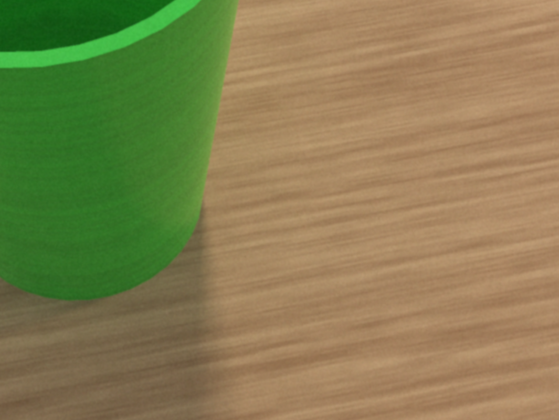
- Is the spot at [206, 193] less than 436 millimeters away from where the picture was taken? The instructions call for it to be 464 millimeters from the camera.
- yes
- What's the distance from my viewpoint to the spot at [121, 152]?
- roughly 273 millimeters
